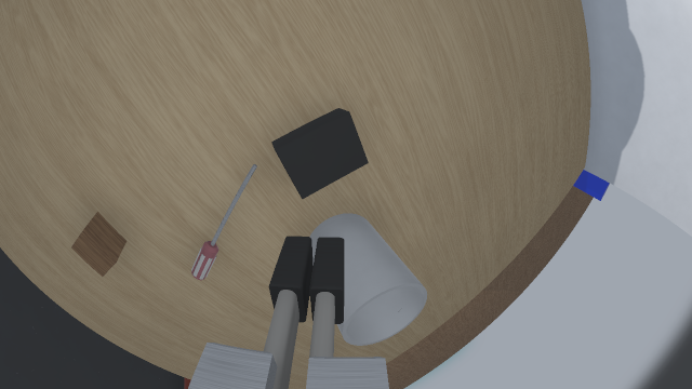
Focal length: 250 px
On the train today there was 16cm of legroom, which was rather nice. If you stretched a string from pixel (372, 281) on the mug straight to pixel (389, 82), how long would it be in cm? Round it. ~16cm
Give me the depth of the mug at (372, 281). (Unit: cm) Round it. ~17cm
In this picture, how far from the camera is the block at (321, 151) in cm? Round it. ~18cm
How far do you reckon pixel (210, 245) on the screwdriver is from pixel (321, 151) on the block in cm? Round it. ~12cm
